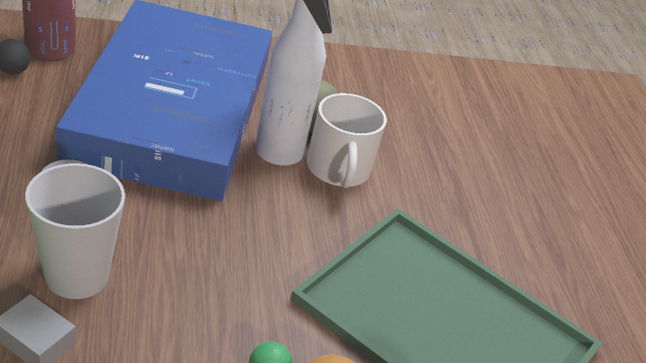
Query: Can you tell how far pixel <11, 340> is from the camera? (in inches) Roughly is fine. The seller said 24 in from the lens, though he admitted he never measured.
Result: Roughly 27 in.
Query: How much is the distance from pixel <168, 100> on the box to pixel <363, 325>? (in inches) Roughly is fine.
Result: Roughly 14 in.
